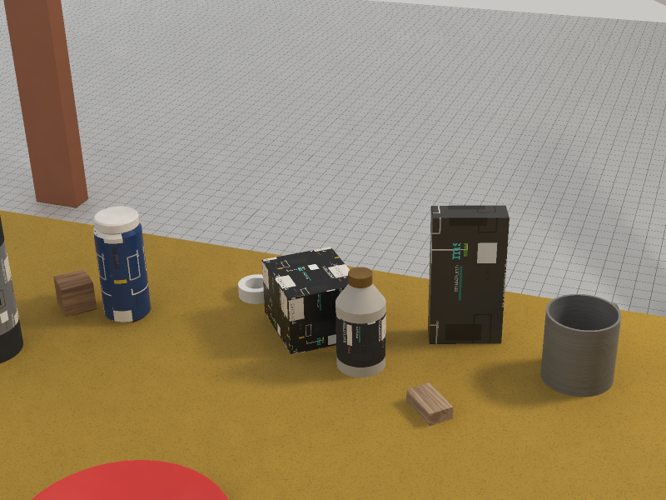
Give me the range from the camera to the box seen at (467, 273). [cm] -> 132
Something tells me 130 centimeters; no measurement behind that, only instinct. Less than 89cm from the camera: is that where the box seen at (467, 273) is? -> no
